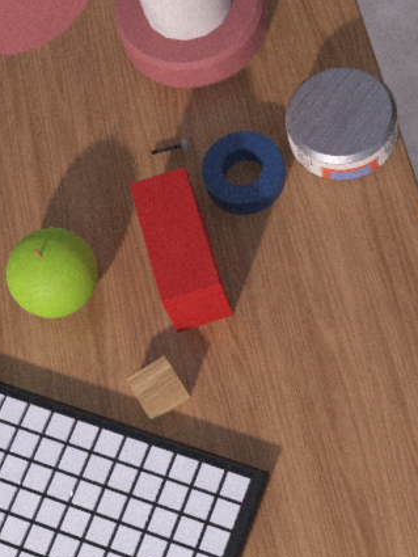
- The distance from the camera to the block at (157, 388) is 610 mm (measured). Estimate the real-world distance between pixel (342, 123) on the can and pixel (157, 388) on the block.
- About 175 mm.
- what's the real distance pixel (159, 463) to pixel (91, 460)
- About 35 mm.
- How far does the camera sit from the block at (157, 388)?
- 610 mm.
